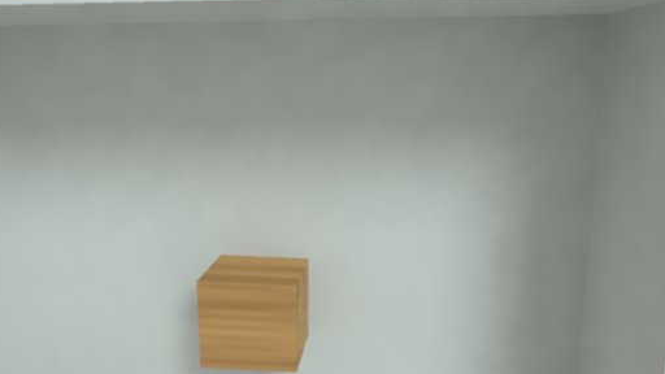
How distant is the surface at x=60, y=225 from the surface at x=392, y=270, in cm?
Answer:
From the surface at x=392, y=270 to the surface at x=60, y=225 it is 11.1 centimetres.
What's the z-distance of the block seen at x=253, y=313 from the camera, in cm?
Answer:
Measured from the camera, the block seen at x=253, y=313 is 16.2 centimetres away.
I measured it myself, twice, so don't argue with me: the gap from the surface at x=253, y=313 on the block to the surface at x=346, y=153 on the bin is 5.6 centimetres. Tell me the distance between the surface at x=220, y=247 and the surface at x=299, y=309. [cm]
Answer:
The Euclidean distance from the surface at x=220, y=247 to the surface at x=299, y=309 measures 3.7 centimetres.
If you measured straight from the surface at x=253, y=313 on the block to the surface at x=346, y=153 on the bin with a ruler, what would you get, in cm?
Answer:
The direct distance between the surface at x=253, y=313 on the block and the surface at x=346, y=153 on the bin works out to 5.6 centimetres.
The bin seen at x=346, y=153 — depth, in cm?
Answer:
The bin seen at x=346, y=153 has a depth from the camera of 17.3 centimetres.
